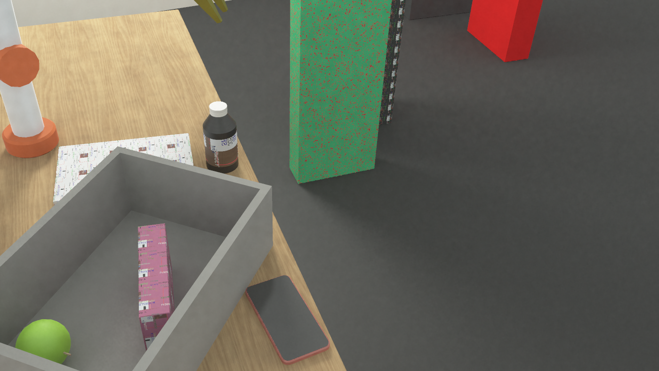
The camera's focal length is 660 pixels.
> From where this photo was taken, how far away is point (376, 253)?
82.3 inches
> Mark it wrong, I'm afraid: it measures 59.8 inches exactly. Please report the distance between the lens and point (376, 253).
59.8 inches
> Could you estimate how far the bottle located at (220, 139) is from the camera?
32.2 inches
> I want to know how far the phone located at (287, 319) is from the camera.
26 inches
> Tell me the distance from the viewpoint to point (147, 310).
23 inches
